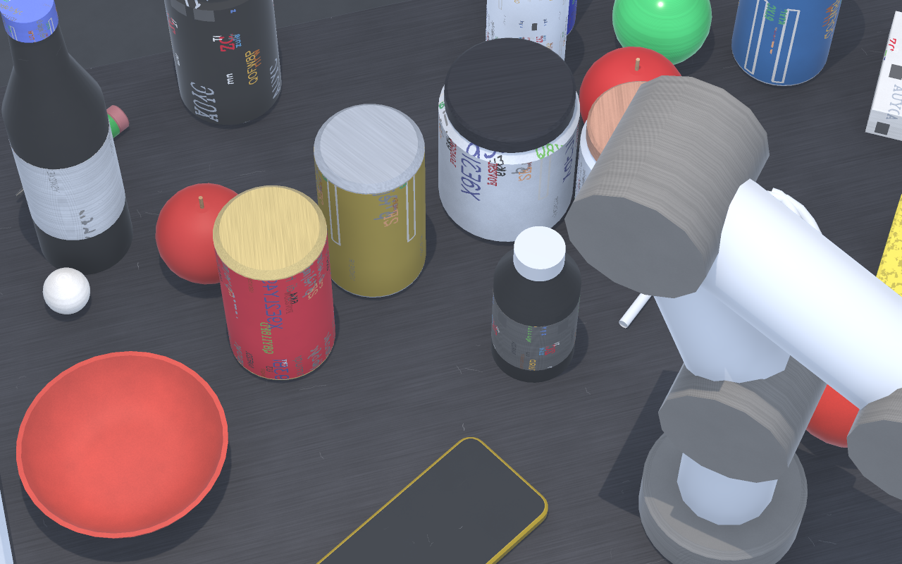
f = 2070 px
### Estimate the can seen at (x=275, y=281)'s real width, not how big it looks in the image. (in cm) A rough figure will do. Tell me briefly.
Close to 6cm.

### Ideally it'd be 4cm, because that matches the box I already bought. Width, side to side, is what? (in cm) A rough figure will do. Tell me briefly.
About 6cm across.

